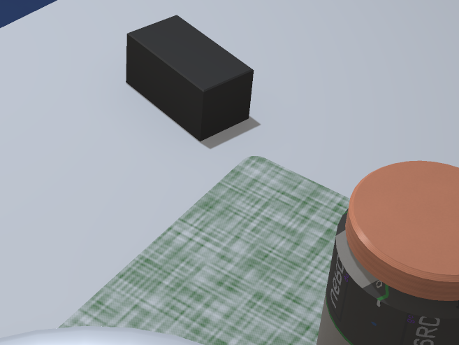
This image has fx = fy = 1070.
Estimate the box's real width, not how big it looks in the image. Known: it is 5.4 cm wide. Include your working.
Actual span = 5.4 cm (your figure)
So the width is 5.4 cm.
